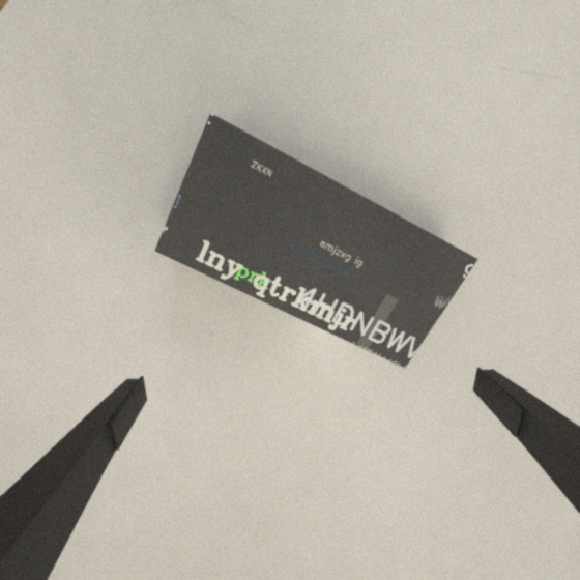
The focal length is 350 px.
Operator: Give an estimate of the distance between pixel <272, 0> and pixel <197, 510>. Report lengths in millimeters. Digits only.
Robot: 292
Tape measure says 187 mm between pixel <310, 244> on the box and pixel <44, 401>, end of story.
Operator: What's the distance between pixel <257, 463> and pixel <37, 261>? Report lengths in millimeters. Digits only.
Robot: 174
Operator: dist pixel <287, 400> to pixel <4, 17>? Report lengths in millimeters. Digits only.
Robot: 231
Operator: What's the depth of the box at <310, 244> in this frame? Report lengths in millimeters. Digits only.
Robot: 149
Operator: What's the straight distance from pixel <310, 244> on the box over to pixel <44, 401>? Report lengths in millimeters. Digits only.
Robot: 187
